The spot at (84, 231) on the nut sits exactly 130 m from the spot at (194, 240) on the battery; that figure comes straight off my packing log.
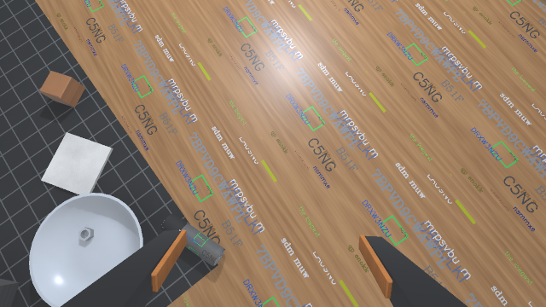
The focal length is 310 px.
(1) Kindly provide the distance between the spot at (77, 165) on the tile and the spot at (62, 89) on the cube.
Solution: 91 mm
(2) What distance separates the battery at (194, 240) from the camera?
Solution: Roughly 327 mm from the viewpoint.
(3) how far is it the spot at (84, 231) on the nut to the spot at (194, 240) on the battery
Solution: Roughly 130 mm. The 130 m figure must have the wrong number or unit.
